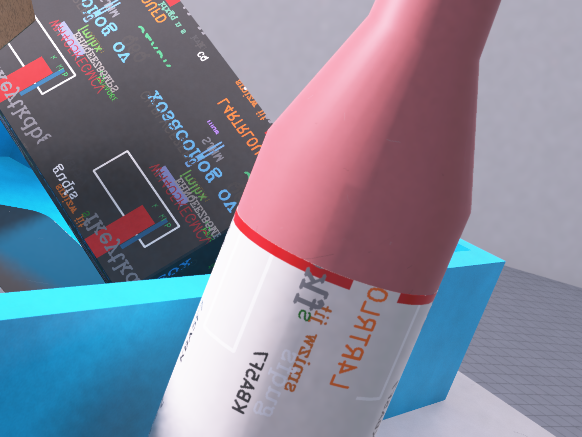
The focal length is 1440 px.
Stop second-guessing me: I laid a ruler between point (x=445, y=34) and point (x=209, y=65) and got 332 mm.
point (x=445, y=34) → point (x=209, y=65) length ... 332 mm.
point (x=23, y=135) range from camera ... 799 mm.
